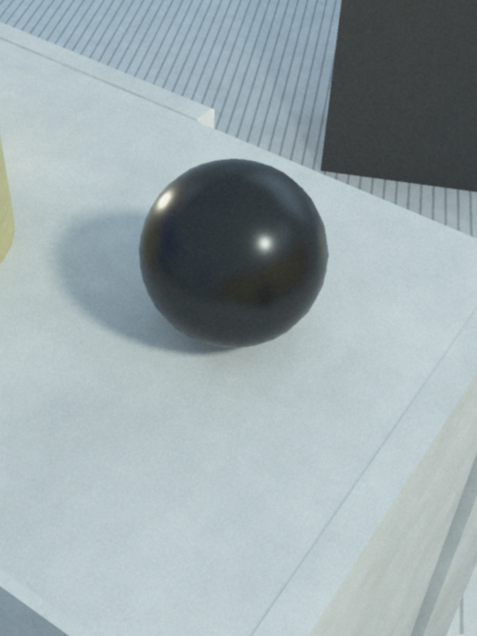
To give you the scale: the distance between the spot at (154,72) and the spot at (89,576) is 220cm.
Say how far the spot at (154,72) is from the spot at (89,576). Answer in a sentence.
I get 220cm.
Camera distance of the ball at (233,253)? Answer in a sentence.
The camera is 22.3cm from the ball at (233,253).
